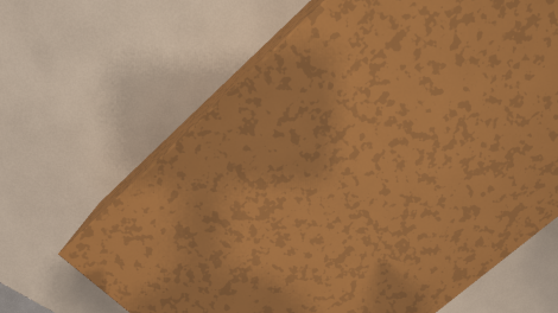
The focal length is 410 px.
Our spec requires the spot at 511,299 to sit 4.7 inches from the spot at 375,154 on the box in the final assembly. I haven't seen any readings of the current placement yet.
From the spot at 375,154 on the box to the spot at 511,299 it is 5.7 inches.
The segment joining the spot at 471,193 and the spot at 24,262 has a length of 7.6 inches.
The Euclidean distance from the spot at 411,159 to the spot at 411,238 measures 1.2 inches.
